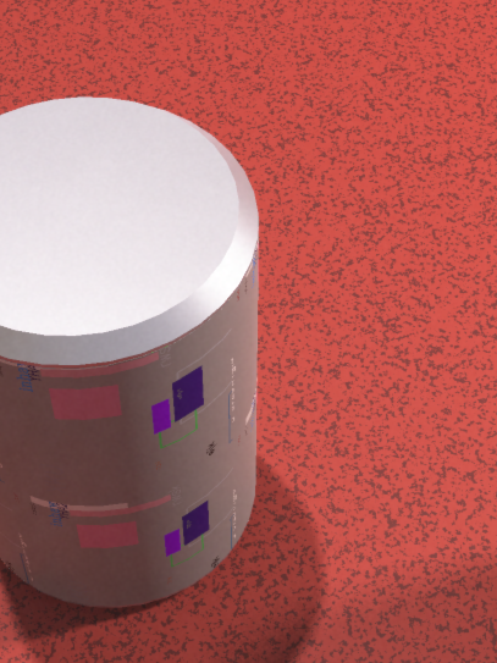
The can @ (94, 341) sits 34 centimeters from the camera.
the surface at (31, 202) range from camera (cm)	36.8
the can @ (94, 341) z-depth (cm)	34
